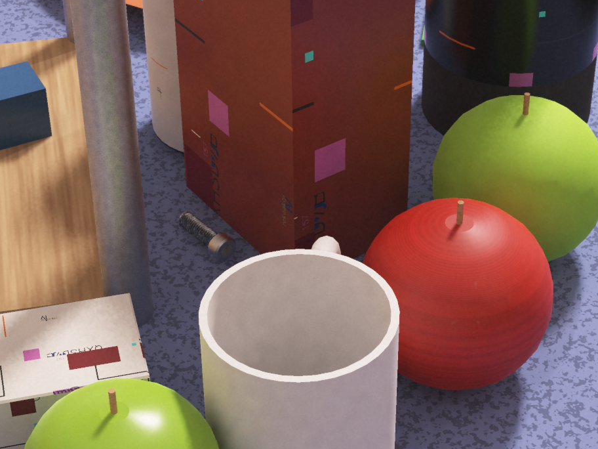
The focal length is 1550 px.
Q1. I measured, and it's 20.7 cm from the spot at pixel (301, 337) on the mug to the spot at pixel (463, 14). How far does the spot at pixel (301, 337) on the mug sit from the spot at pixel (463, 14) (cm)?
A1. 20.7 centimeters

